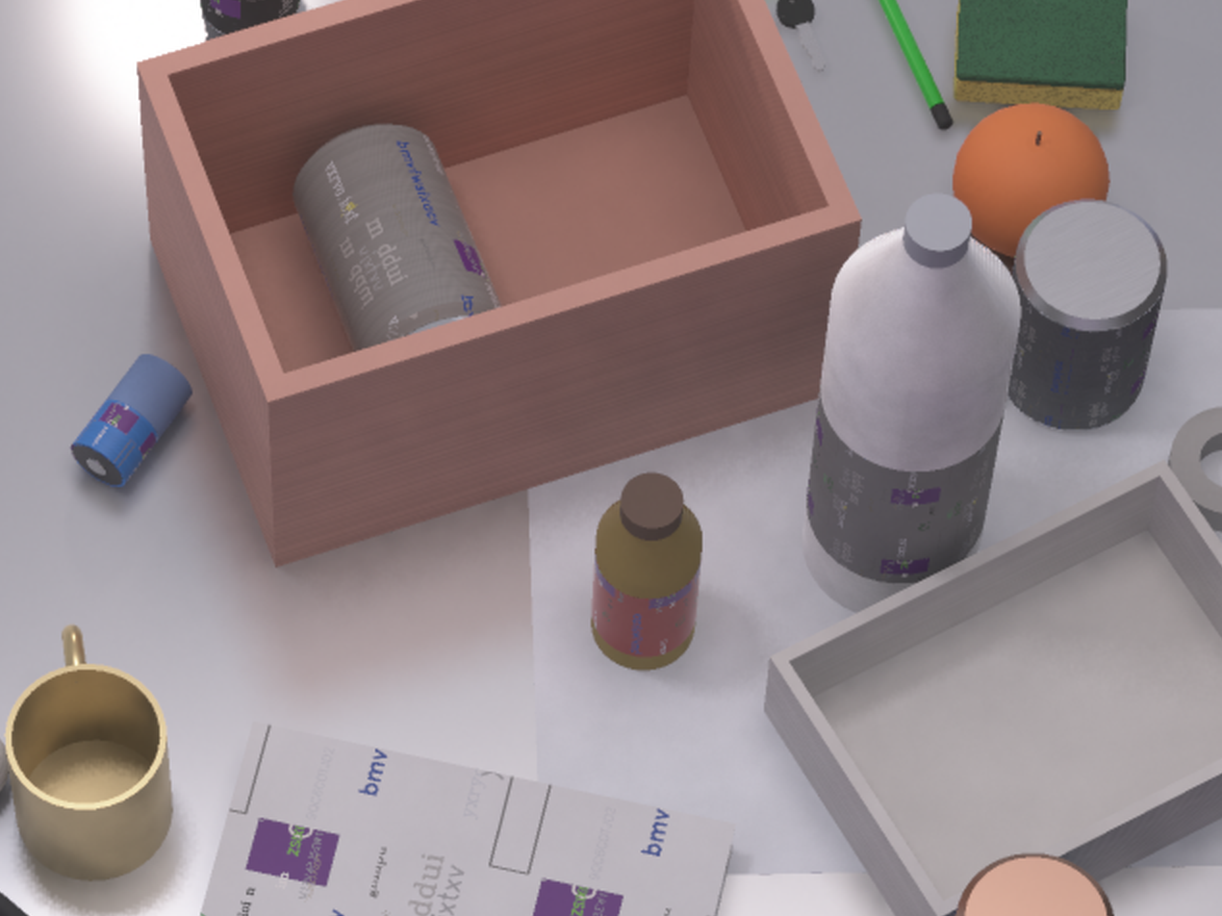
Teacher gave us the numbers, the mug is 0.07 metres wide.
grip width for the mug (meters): 0.07
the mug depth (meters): 2.7
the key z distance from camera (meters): 2.86
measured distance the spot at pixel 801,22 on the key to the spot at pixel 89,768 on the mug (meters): 0.51
